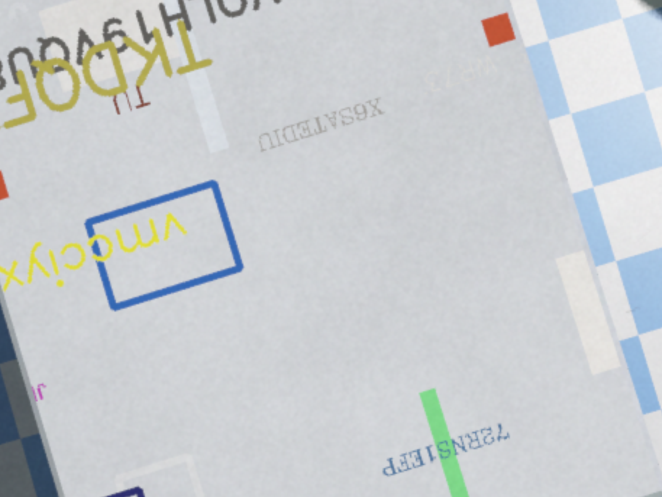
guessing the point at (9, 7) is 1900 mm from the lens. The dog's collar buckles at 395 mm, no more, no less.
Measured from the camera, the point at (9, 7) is 248 mm away.
